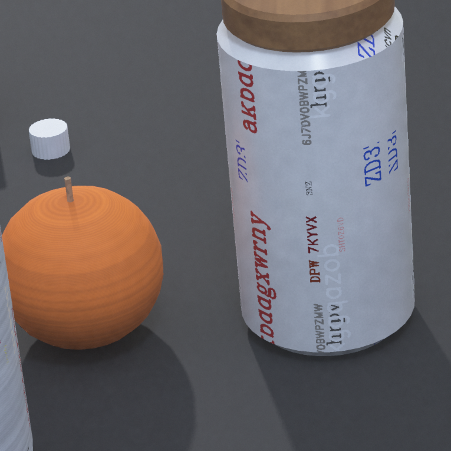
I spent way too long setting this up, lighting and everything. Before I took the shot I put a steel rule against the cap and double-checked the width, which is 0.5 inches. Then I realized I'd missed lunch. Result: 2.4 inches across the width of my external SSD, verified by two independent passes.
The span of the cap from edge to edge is 0.5 inches.
